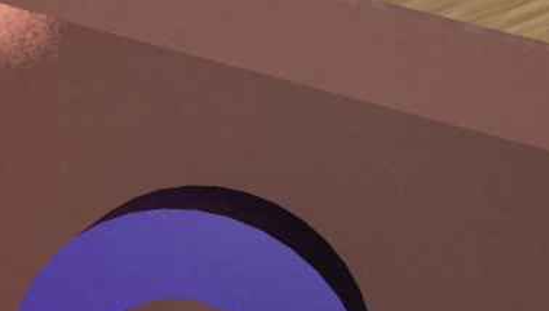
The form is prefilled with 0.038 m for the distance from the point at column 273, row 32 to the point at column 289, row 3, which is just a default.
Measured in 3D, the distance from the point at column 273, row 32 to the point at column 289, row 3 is 0.002 m.
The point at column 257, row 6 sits 0.066 m from the camera.
